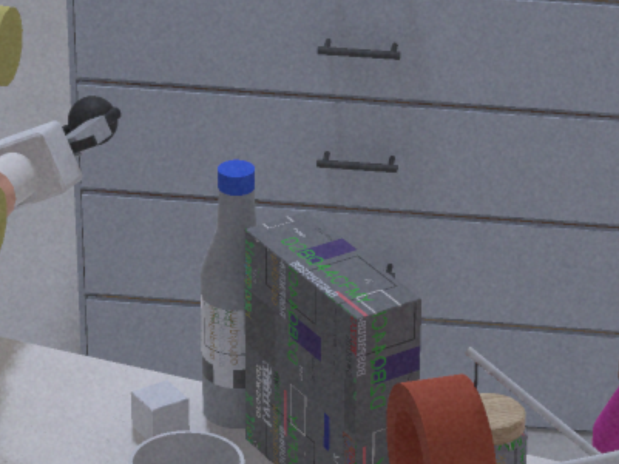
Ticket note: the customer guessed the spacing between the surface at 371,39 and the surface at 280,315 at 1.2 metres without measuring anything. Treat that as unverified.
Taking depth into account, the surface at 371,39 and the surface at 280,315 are 1.55 metres apart.
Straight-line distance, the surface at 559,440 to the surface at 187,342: 0.53 metres.
